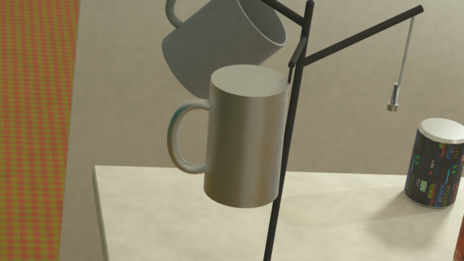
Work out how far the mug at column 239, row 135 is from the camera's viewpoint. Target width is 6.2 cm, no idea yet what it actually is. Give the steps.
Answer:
True size: about 10.5 cm
Endpoints: (167, 128), (283, 140)
Size in the image = sqrt((283 - 167)^2 + (140 - 128)^2) = 117 px
Focal length: about 1260 px
Distance = focal length * true size / size in the image = 1260 * 10.5 / 117 = 113.1 cm
